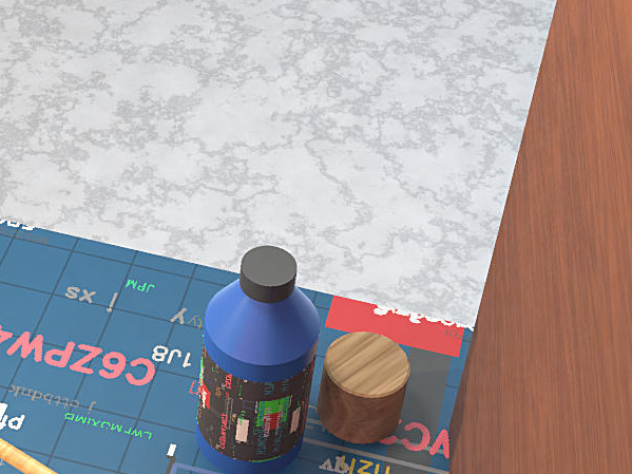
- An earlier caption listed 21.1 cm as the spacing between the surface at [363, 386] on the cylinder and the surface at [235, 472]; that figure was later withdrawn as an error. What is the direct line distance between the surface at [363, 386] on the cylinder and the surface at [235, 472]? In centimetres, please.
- ~8.8 cm
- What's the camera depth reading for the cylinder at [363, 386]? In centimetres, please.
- ~92.6 cm
